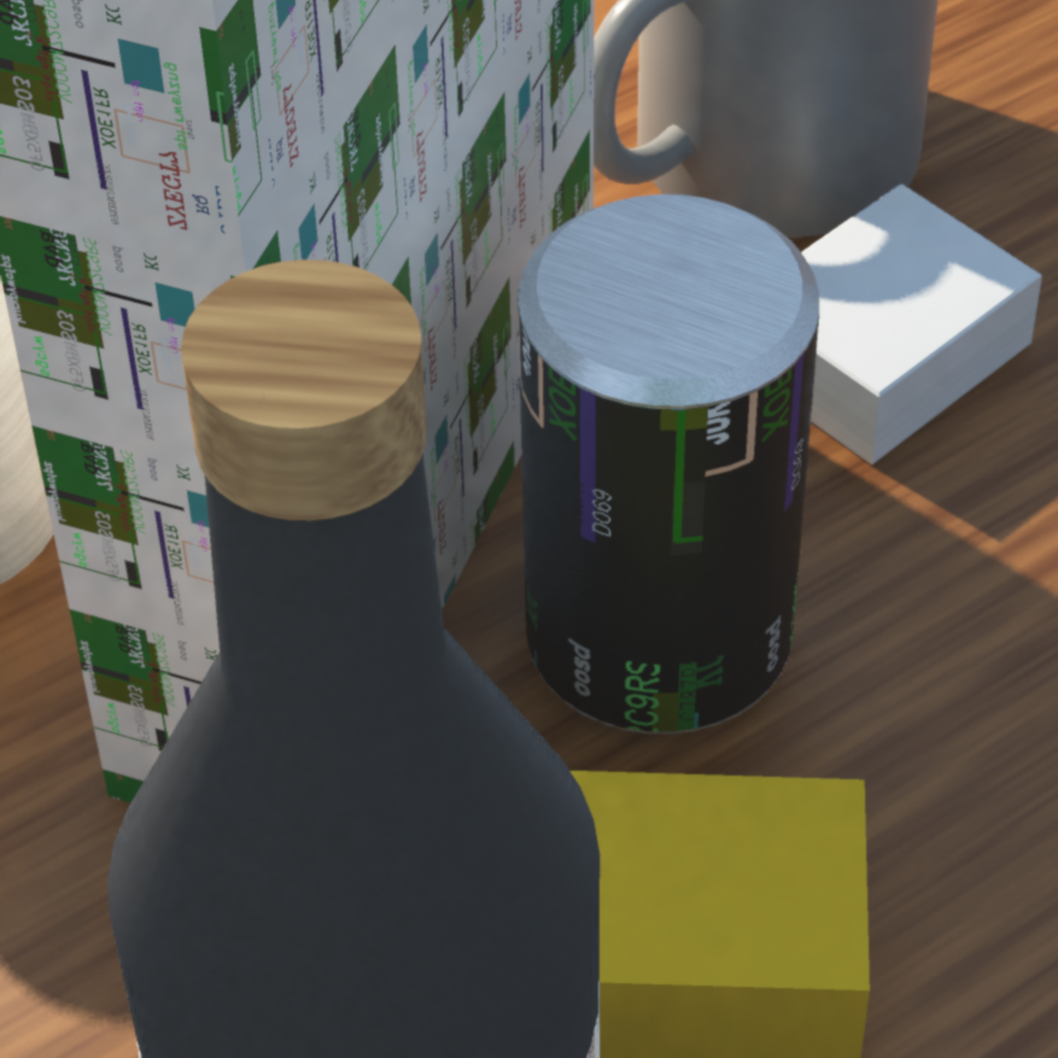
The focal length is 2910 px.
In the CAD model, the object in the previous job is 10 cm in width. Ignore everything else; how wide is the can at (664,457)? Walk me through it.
Depth ~ 65.6 cm
Endpoints: (522, 464), (806, 464)
Span in the image = 806 - 522 = 284 px
True span = depth * span in the image / focal length = 65.6 * 284 / 2910 = 6.4 cm
